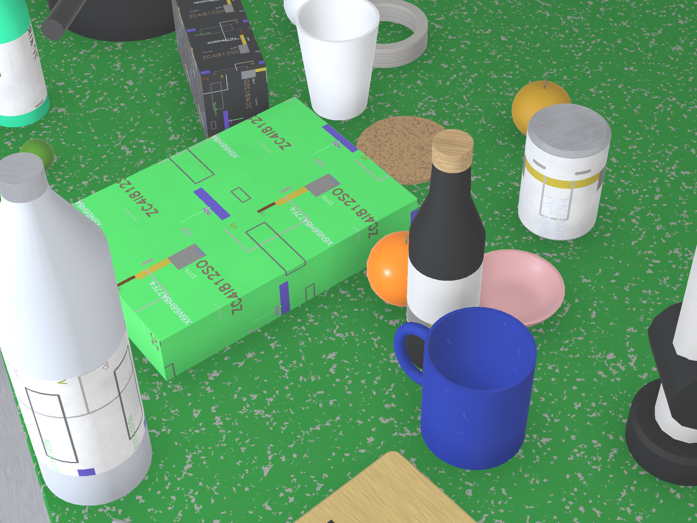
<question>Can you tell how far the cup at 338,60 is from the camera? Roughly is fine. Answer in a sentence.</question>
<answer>The range from the camera to the cup at 338,60 is 123 cm.</answer>
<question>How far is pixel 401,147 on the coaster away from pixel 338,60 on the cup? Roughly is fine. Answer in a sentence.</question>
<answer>Pixel 401,147 on the coaster and pixel 338,60 on the cup are 11 cm apart.</answer>
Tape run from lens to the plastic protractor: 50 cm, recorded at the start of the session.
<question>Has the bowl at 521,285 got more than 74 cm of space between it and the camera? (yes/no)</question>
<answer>yes</answer>
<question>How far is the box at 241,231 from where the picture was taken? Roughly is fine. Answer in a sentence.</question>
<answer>Measured from the camera, the box at 241,231 is 111 cm away.</answer>
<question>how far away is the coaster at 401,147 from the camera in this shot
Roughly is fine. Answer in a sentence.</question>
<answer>The coaster at 401,147 sits 126 cm from the camera.</answer>
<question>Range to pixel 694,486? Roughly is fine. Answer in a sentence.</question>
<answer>The z-distance from the camera to pixel 694,486 is 97 cm.</answer>
